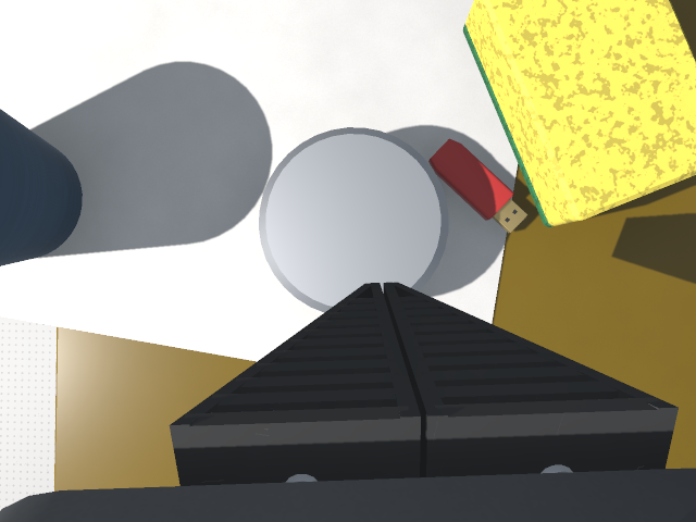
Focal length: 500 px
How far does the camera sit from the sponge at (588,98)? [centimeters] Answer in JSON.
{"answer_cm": 20.9}
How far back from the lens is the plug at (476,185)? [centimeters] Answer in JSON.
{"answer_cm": 24.1}
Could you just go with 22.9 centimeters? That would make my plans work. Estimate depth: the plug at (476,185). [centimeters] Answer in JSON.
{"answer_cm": 24.1}
